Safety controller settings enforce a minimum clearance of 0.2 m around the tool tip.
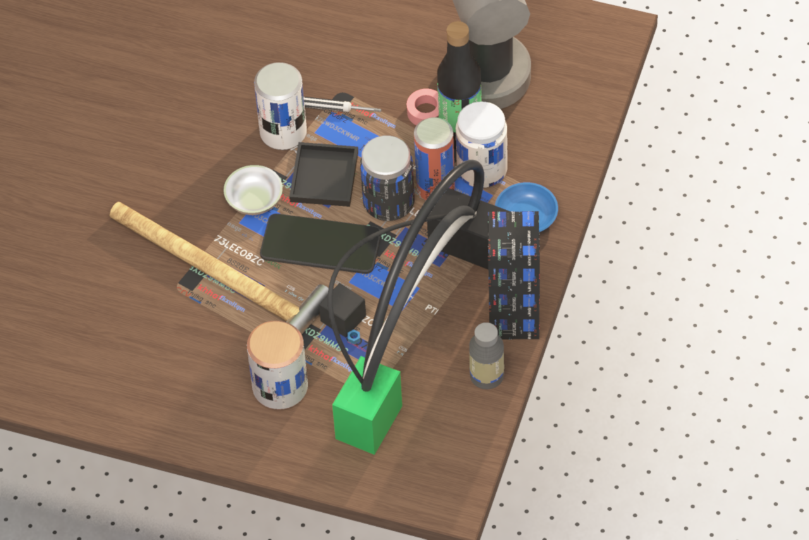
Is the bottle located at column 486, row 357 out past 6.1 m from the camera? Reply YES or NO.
NO
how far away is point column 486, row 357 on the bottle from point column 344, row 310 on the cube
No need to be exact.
Looks like 0.2 m.
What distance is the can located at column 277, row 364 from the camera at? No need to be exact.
4.2 m from the camera.
